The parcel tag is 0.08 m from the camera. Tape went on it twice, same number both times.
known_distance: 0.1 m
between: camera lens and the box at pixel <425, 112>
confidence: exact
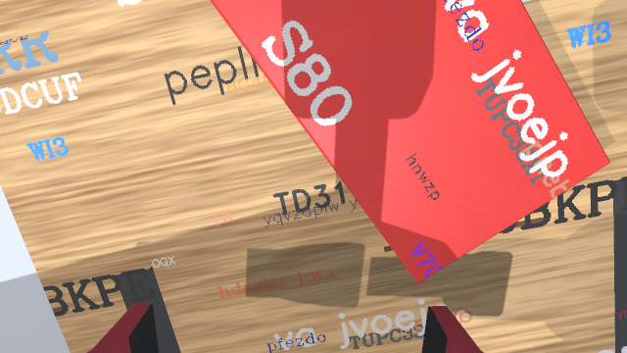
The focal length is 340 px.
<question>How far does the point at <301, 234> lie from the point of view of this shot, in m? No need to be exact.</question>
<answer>0.14</answer>
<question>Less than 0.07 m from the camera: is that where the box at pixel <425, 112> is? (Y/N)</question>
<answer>N</answer>
